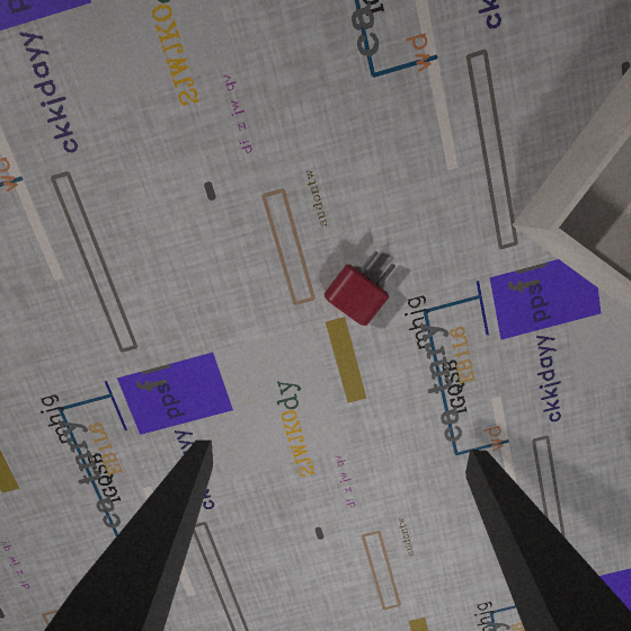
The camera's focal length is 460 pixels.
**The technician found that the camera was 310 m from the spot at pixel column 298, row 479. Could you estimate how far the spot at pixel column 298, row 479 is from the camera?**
About 306mm, going by the photo. Is 310 m a typo?

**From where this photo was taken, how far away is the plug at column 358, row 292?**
259mm

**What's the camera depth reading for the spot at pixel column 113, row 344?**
280mm

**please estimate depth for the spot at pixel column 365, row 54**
244mm

